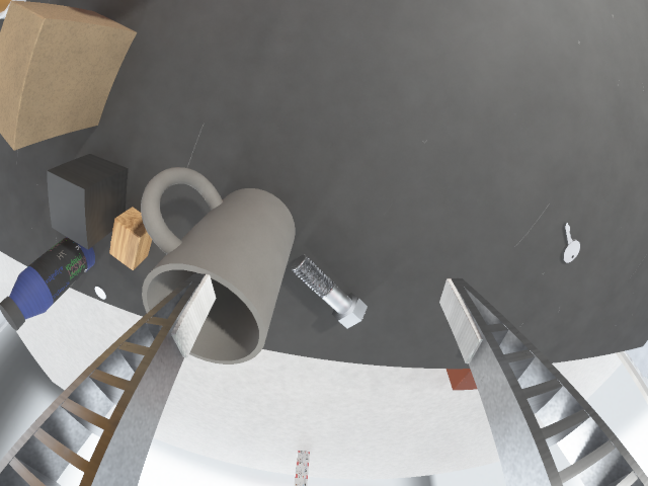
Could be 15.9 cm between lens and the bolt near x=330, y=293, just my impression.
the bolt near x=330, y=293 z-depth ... 20.5 cm
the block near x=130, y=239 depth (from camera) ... 18.2 cm
